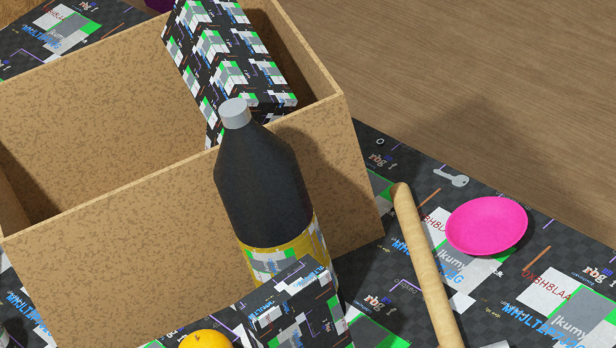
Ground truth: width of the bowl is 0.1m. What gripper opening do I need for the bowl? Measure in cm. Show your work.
Physical span = 10.0 cm (given)
So the width is 10.0 cm.
